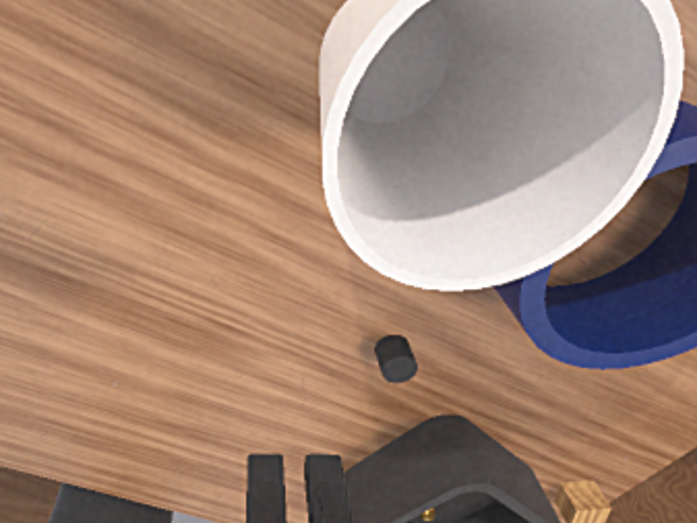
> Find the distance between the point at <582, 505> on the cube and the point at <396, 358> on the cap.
~0.182 m
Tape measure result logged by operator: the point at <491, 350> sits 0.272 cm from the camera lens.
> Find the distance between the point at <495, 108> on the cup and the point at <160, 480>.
~0.273 m
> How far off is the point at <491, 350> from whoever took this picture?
It looks closer to 0.272 m, so I'd double-check that 0.272 cm.
